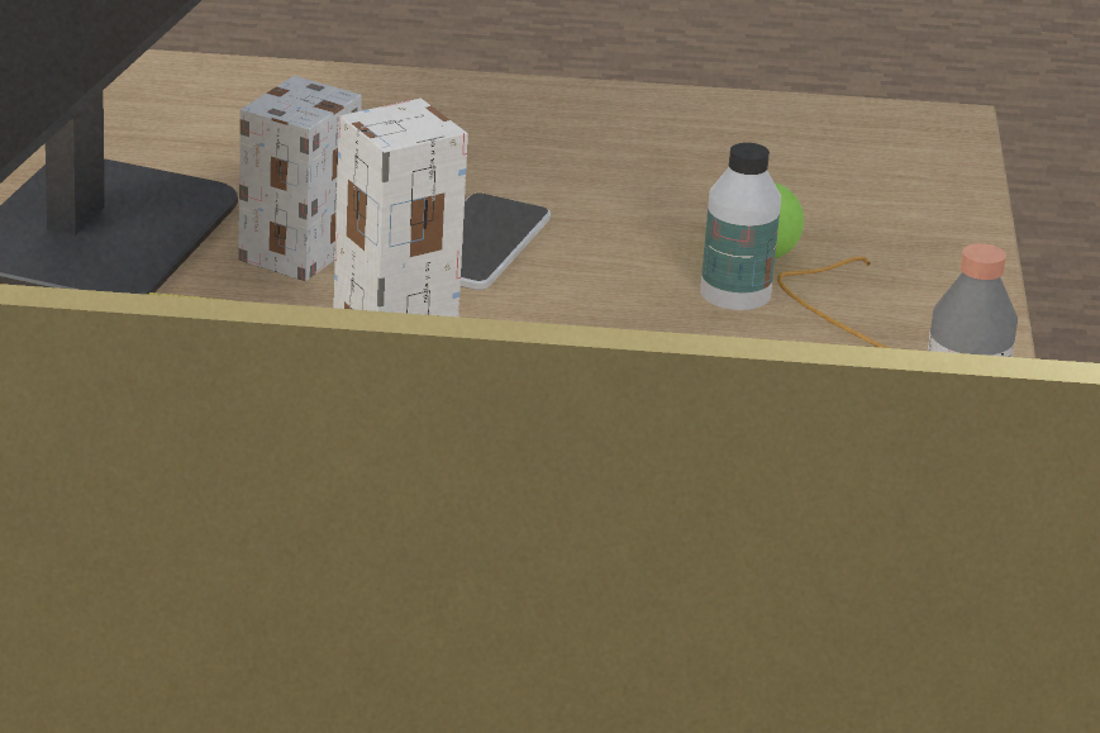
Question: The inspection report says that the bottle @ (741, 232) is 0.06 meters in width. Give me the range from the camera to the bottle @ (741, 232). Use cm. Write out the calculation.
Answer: Actual size = 6.0 cm (as stated)
Edge pixels: (706, 222), (778, 229)
Size in the image = sqrt((778 - 706)^2 + (229 - 222)^2) = 72 px
Focal length: about 3270 px
Distance = focal length * actual size / size in the image = 3270 * 6.0 / 72 = 272.5 cm
